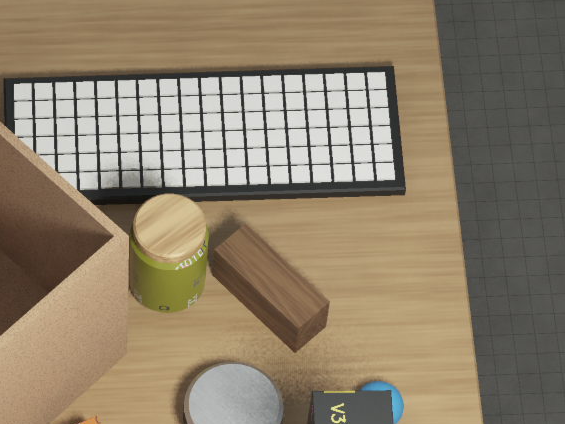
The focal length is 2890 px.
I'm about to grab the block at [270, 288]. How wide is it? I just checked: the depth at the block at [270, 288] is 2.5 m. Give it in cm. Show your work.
Distance from the camera ≈ 250.0 cm (given)
Opposite edges: (249, 309), (290, 265)
Apparent size = √((290 - 249)² + (309 - 265)²) = 60 px
Real size = distance from the camera · apparent size / focal length = 250.0 · 60 / 2890 = 5.2 cm
